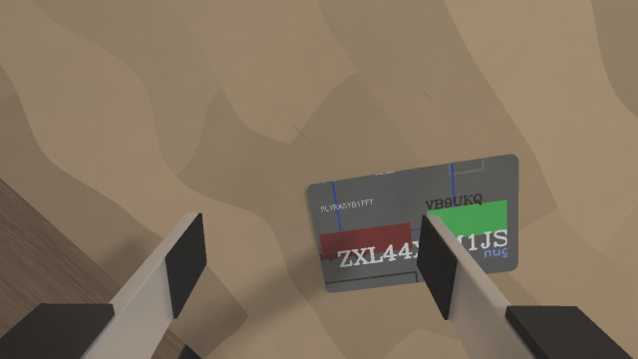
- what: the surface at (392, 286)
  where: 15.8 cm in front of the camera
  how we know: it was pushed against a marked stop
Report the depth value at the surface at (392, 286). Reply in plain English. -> 15.8 cm.
